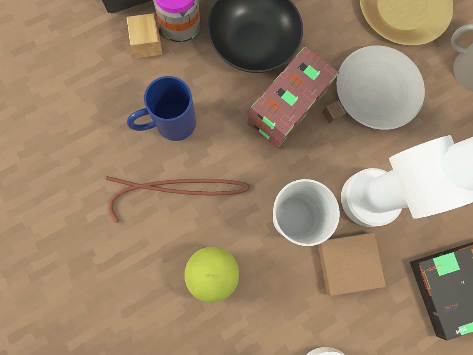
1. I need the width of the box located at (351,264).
9 cm.
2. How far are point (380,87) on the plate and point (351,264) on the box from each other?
30.5 cm.
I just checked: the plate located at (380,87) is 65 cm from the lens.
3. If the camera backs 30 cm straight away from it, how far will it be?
95 cm.
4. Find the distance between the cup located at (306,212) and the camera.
60.4 cm.
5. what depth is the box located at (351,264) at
57.5 cm.
